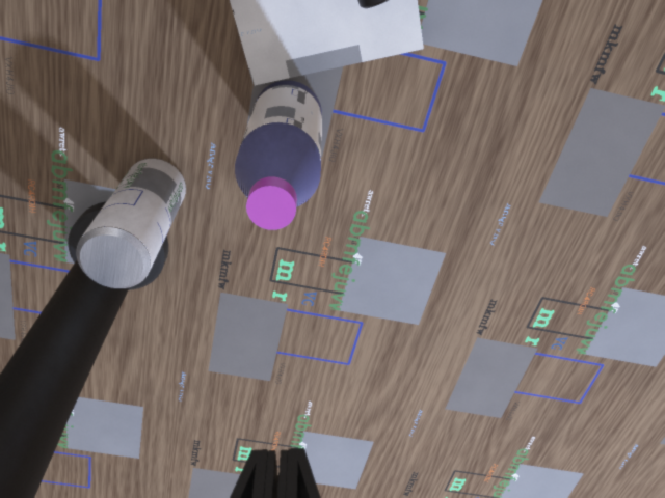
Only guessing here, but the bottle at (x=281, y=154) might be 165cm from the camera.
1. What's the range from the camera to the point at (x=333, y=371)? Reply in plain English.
Somewhere near 66.3cm.
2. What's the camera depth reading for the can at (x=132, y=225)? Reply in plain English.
Its depth is about 42.8cm.
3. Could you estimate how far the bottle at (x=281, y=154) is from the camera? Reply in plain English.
Maybe 37.7cm.
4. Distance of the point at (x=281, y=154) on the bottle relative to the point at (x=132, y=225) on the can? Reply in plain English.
Approximately 13cm.
